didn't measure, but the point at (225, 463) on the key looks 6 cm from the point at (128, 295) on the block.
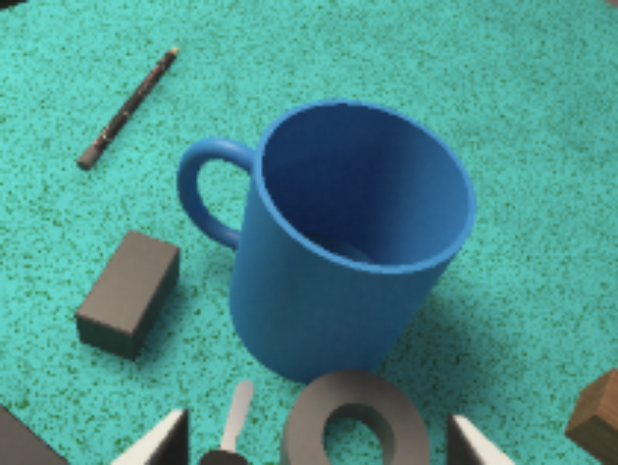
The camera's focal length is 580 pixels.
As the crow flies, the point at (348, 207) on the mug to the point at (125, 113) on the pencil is 15 cm.
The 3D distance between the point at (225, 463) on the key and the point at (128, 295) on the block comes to 8 cm.
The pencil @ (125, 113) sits 35 cm from the camera.
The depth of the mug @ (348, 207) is 31 cm.
